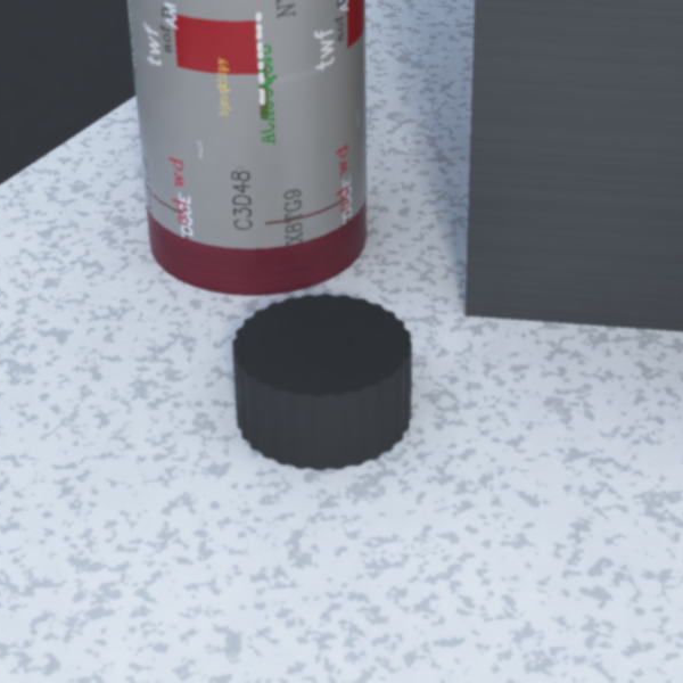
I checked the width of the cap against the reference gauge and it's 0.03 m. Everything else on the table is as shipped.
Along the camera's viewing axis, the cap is 0.29 m out.
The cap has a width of 0.03 m.
